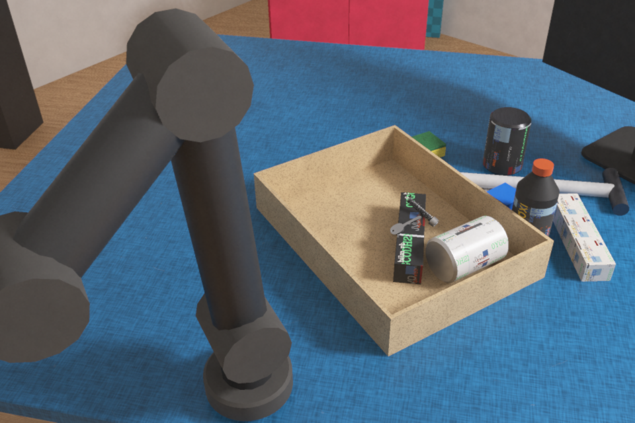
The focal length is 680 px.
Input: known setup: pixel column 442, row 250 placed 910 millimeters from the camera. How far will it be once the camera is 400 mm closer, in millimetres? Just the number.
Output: 510
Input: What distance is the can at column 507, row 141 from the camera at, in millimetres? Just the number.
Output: 1099
